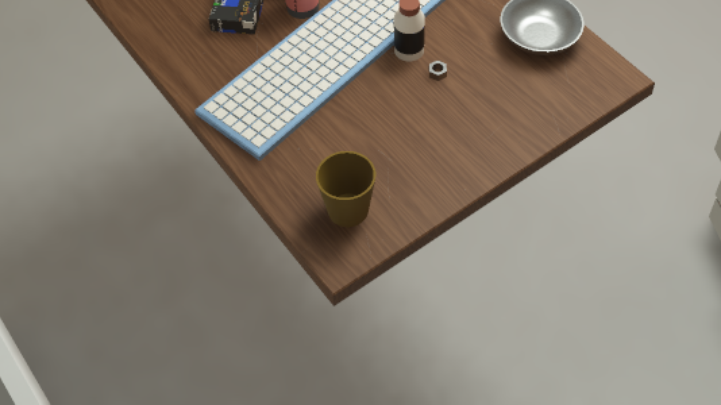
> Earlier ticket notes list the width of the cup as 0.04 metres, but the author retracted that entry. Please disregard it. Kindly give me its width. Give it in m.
0.07 metres
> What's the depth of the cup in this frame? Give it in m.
1.41 metres
